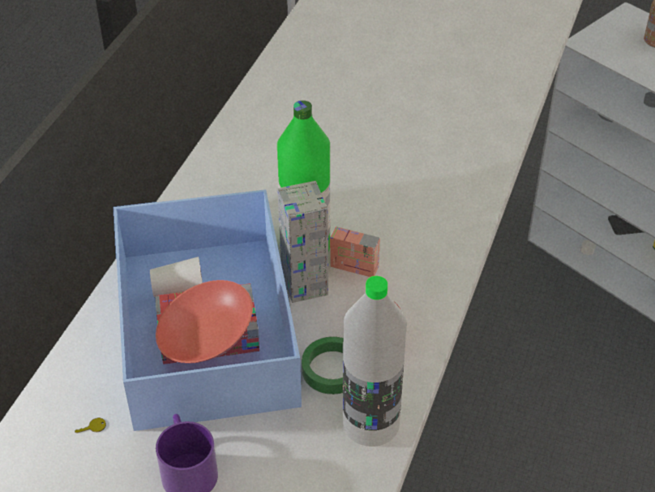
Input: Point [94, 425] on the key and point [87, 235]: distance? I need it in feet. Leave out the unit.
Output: 2.1
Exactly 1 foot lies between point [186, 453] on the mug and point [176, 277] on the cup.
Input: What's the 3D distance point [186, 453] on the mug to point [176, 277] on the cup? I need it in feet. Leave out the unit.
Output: 1
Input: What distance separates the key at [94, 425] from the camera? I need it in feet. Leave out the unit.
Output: 5.6
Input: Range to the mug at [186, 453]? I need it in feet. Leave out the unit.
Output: 5.4
